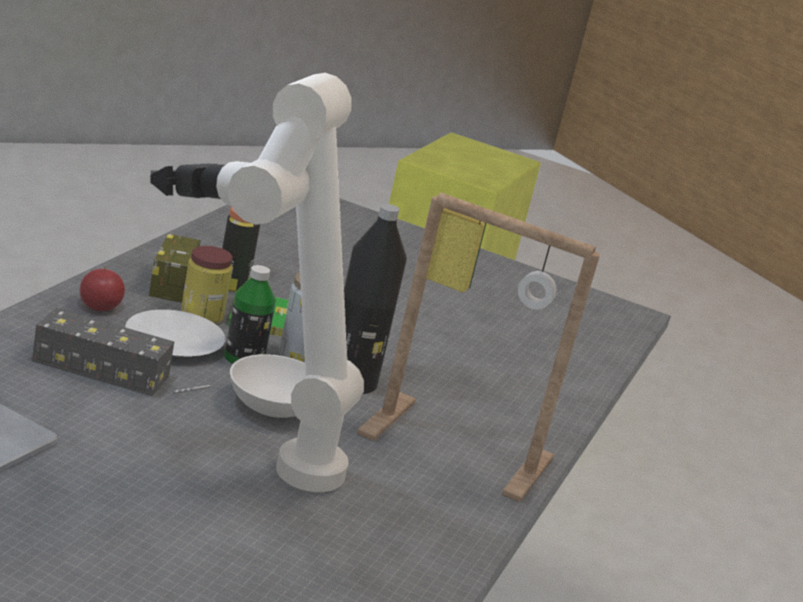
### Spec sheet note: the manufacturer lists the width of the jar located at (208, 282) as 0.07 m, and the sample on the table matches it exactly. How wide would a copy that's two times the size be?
0.14 m

